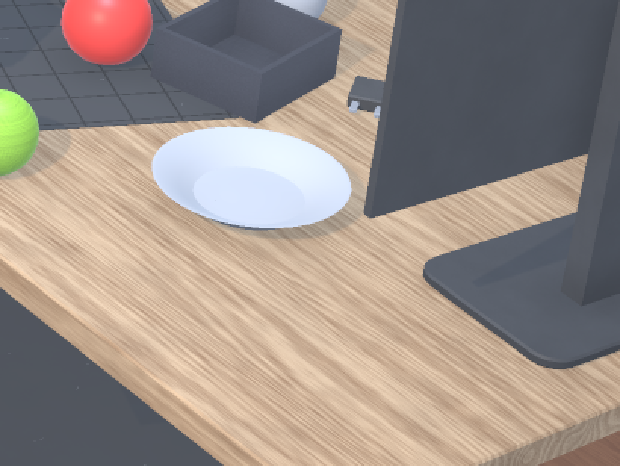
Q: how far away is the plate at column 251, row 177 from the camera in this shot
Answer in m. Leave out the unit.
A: 2.53
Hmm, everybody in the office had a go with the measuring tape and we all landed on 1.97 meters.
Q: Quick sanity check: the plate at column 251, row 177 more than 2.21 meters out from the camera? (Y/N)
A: N.
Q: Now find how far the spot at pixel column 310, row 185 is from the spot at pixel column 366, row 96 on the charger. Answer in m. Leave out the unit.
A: 0.13
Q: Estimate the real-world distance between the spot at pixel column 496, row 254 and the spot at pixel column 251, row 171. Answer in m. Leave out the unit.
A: 0.18
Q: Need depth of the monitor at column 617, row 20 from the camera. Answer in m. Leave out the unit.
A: 1.79
